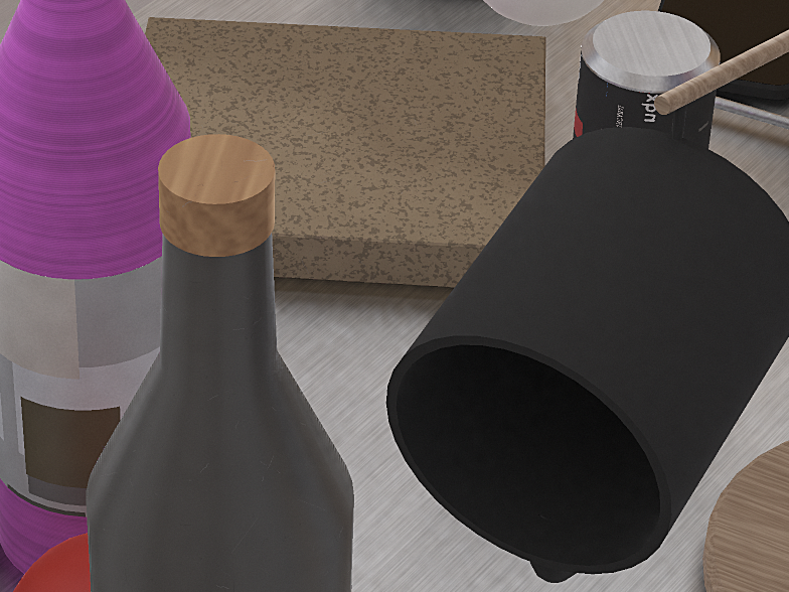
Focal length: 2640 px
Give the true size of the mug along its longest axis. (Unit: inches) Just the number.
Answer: 4.6
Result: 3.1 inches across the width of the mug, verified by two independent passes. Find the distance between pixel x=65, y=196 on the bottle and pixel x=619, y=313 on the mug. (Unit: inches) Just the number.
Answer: 10.2
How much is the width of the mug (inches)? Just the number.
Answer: 3.1
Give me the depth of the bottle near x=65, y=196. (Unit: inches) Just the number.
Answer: 34.2
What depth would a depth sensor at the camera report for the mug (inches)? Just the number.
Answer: 25.9
